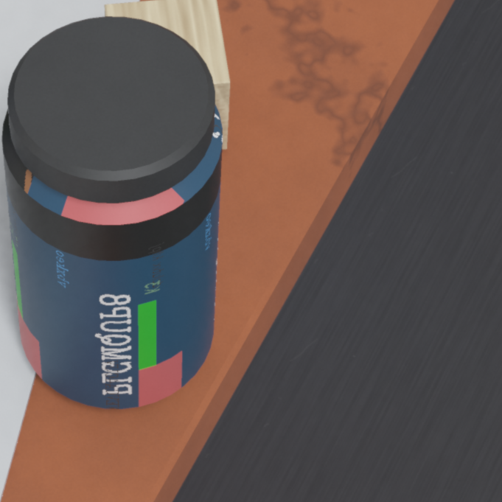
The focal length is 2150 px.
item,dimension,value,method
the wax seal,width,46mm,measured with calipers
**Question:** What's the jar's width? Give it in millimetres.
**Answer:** 63mm.

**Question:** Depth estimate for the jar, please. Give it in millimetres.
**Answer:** 612mm.

